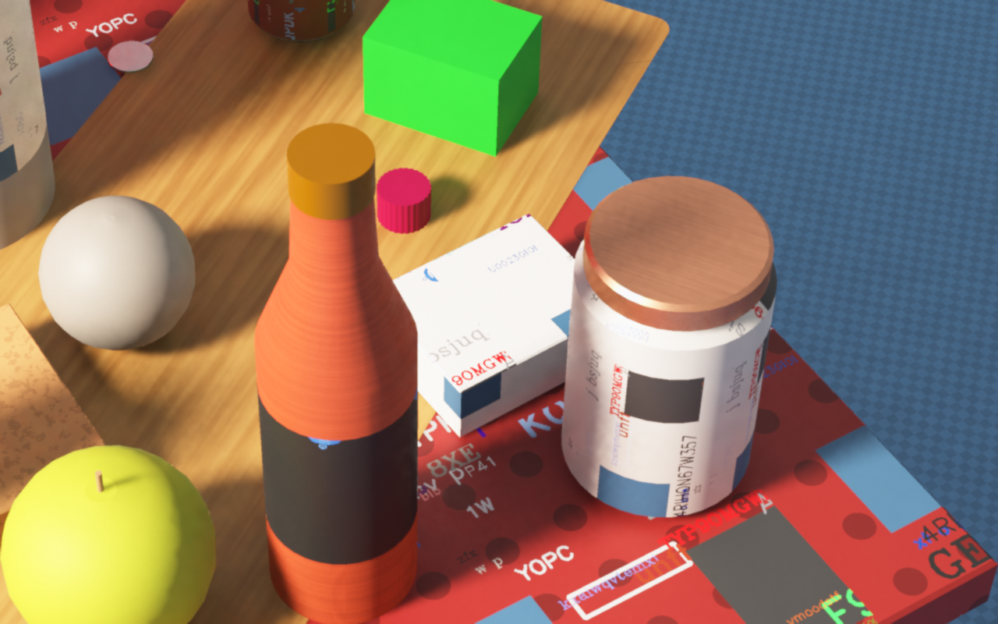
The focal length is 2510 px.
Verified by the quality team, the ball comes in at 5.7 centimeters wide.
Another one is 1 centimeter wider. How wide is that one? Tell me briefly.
That comes to 6.7 centimeters.
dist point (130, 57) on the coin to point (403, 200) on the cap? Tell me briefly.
Straight line: 15.4 centimeters.
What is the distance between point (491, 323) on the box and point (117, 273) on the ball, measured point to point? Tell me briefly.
Straight line: 13.9 centimeters.
